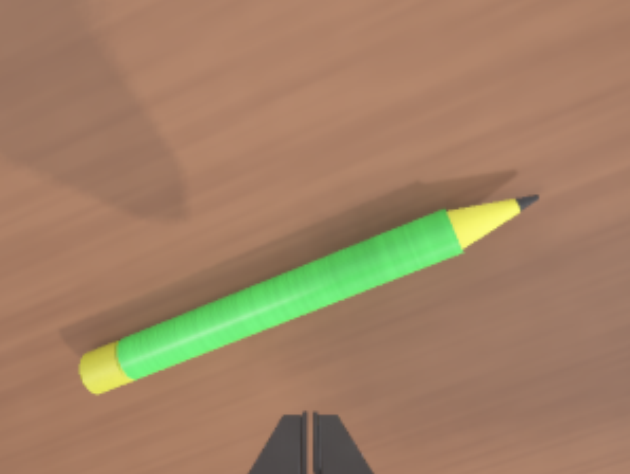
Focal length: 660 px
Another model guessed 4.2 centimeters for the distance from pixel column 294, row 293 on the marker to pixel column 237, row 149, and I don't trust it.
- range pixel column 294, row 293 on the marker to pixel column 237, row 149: 3.7 centimeters
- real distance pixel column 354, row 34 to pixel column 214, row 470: 13.4 centimeters
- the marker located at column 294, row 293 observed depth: 16.1 centimeters
